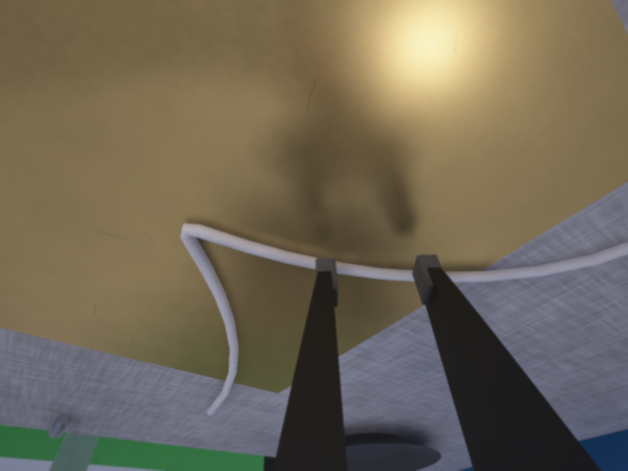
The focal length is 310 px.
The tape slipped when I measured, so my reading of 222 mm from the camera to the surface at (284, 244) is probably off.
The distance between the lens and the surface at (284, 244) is 134 mm.
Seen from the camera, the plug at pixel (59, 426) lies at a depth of 249 mm.
